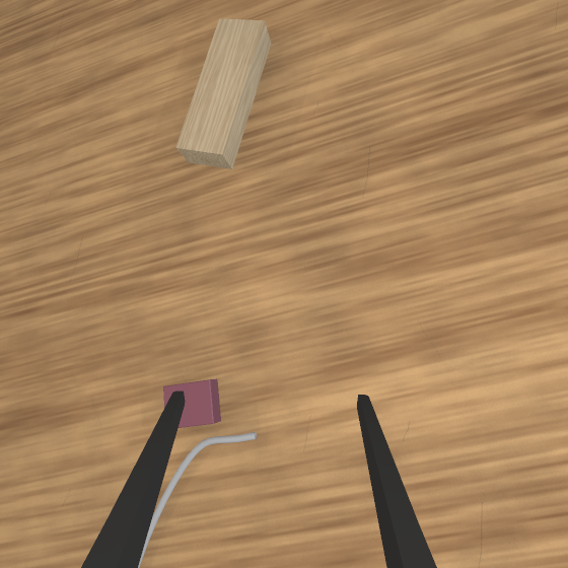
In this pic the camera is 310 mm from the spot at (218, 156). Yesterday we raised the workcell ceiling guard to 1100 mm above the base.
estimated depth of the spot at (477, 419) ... 249 mm
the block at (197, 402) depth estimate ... 274 mm
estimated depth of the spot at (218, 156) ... 310 mm
